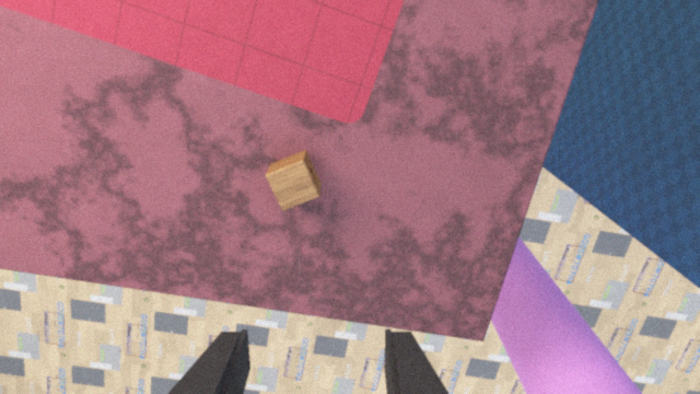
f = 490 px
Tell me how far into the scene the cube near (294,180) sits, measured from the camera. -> 304 mm
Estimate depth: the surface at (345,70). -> 306 mm
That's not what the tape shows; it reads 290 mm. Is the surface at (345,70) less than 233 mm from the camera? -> no
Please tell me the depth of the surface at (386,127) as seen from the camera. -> 303 mm
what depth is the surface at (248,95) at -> 295 mm
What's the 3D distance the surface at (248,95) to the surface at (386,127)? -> 86 mm
